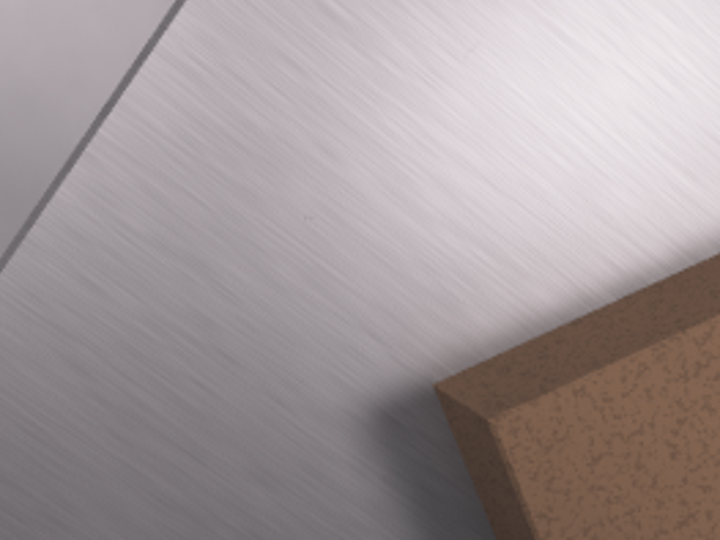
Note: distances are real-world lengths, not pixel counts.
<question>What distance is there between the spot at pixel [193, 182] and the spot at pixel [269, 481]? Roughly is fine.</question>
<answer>7 cm</answer>
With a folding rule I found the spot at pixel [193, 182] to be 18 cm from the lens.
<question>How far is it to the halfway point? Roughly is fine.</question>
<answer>9 cm</answer>
